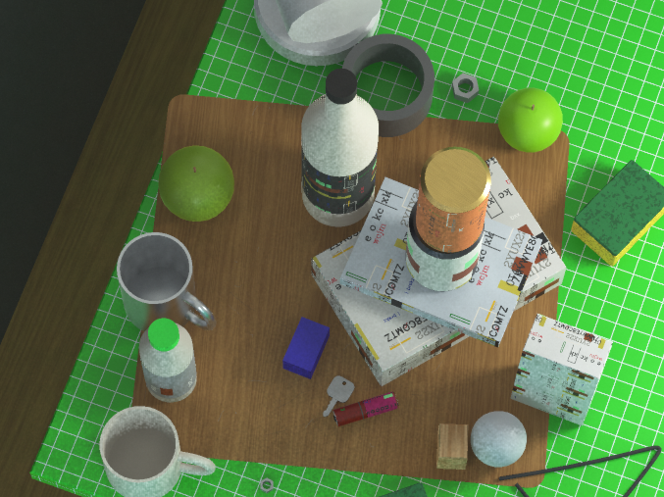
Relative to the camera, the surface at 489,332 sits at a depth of 2.8 m.
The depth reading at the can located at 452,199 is 2.6 m.
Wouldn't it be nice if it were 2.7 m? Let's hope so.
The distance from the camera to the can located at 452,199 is 2.6 m.
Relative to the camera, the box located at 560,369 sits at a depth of 2.7 m.
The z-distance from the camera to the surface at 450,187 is 2.6 m.
